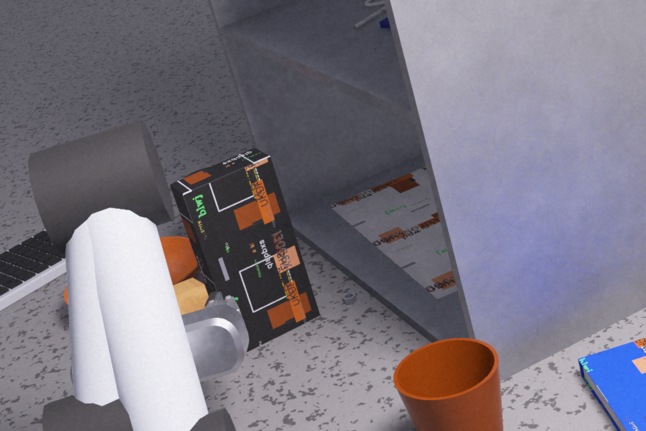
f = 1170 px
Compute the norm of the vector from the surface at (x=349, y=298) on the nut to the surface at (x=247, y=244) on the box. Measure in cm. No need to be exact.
roughly 13 cm
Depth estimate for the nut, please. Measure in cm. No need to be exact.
The camera is 116 cm from the nut.
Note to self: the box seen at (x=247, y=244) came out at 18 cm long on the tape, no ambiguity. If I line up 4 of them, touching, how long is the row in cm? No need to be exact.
That would be 72 cm.
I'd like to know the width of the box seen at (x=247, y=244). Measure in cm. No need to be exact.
10 cm
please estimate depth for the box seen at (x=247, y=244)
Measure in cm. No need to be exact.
That's 109 cm.
